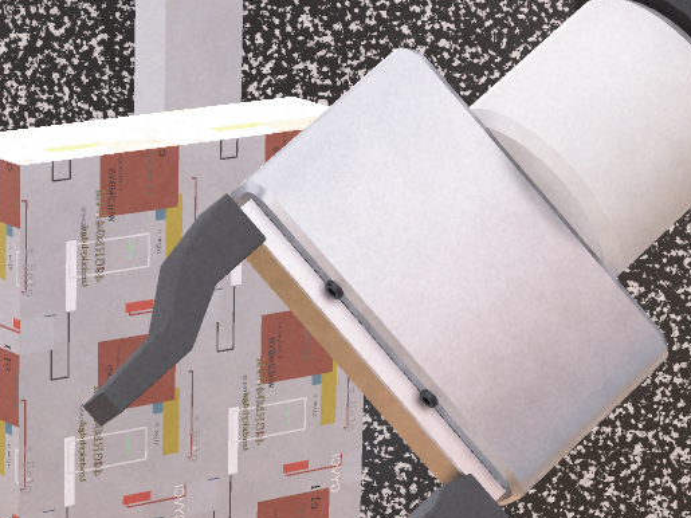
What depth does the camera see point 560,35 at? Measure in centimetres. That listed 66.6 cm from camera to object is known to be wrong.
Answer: 93
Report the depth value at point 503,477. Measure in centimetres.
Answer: 89.9
